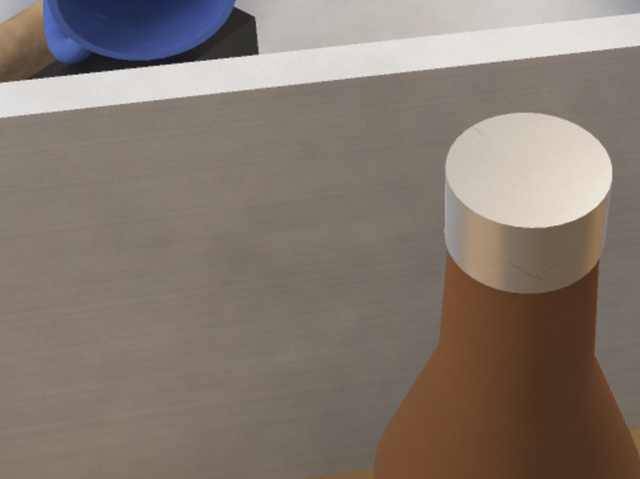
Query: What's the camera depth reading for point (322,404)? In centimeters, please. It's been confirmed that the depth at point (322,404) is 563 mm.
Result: 56.3
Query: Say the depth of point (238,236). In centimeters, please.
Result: 49.3
